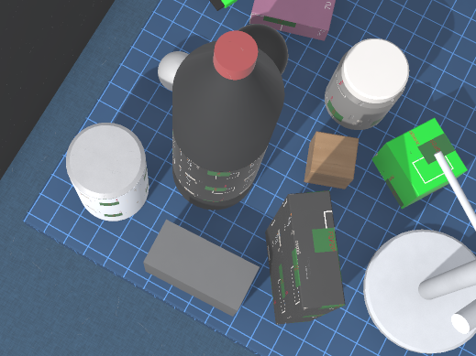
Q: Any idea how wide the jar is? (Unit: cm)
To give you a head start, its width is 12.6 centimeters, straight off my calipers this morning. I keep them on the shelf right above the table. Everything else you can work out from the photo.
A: 12.6 centimetres.
